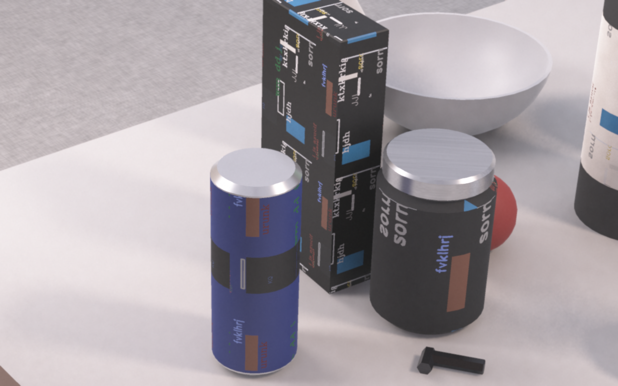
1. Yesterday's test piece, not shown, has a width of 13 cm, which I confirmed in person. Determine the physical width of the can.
Close to 5.2 cm.
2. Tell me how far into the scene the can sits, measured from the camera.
78.6 cm.
